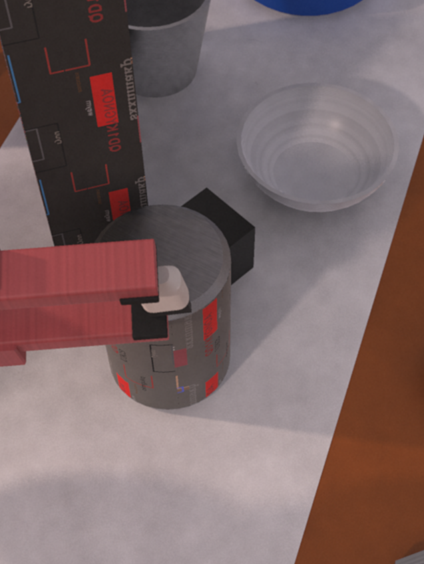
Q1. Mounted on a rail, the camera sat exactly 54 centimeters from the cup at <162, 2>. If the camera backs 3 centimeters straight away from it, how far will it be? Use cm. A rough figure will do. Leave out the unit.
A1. 57

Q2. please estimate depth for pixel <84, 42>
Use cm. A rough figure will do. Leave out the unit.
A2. 32

